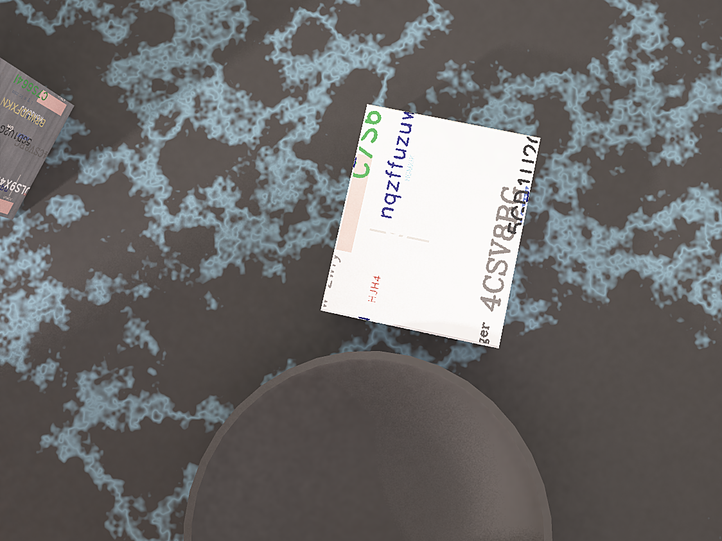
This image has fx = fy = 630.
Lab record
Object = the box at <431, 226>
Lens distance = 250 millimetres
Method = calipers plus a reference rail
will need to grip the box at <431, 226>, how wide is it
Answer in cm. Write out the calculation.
Distance from the camera ≈ 25.0 cm (given)
Opposite edges: (343, 208), (519, 243)
Size in the image = √((519 − 343)² + (243 − 208)²) = 179 px
True size = distance from the camera × size in the image ÷ focal length = 25.0 × 179 ÷ 630 = 7.1 cm
